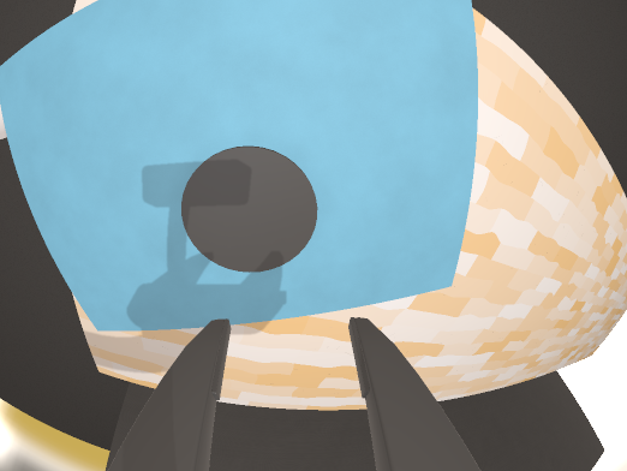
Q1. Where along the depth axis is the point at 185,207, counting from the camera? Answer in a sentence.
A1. In camera coordinates, the point at 185,207 has a depth of 18.7 centimetres.

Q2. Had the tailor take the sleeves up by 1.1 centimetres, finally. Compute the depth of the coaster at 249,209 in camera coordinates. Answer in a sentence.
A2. The range from the camera to the coaster at 249,209 is 19.6 centimetres.

